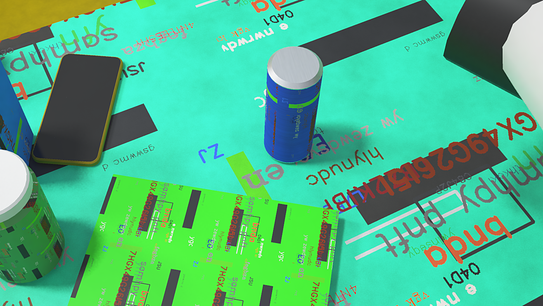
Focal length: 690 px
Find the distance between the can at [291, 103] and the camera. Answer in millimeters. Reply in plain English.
Roughly 653 mm from the viewpoint.
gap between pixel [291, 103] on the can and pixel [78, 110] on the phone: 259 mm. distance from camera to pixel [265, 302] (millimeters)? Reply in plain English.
The camera is 640 mm from pixel [265, 302].
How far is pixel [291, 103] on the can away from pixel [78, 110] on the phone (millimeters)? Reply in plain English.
That's given as 259 mm.
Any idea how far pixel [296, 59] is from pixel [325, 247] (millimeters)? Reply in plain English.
184 mm
